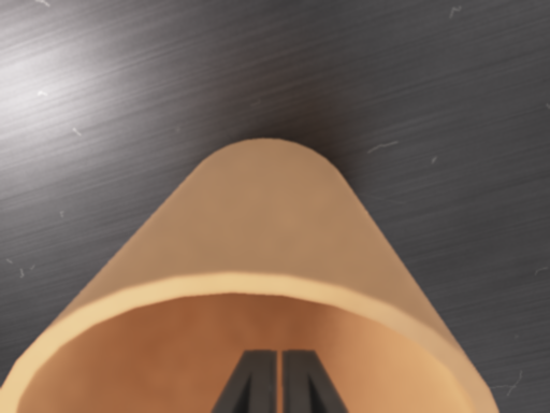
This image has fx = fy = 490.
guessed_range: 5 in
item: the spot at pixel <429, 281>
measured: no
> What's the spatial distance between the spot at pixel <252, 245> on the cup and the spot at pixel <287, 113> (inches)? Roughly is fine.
3 in
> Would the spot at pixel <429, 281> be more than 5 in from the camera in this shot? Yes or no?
yes
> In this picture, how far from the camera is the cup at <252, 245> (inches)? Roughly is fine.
The camera is 3 in from the cup at <252, 245>.
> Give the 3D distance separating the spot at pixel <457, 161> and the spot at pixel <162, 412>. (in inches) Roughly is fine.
It's about 4 in.
